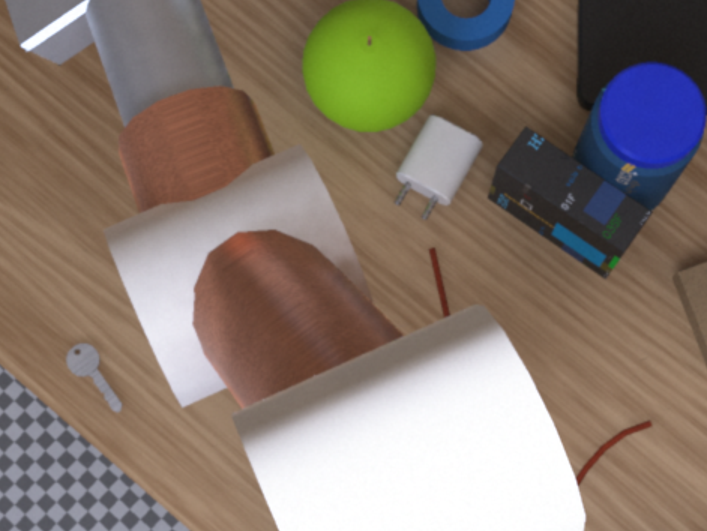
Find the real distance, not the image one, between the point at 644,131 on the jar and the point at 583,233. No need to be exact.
0.08 m

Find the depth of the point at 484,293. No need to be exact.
1.02 m

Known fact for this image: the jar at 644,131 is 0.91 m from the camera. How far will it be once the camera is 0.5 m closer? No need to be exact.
0.41 m

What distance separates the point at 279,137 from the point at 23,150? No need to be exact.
0.16 m

